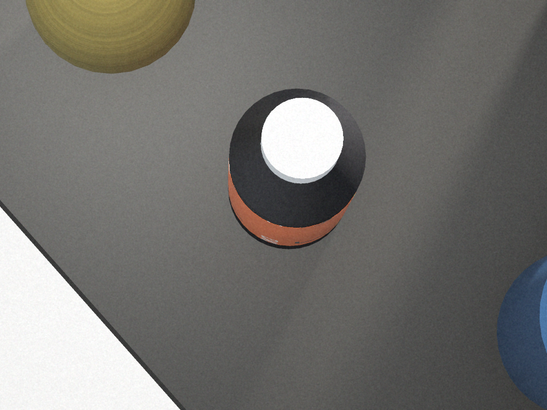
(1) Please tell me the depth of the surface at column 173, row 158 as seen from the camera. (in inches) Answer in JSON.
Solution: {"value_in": 30.8}
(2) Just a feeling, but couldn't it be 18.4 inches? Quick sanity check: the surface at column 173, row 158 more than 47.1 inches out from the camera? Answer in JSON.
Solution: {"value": false}
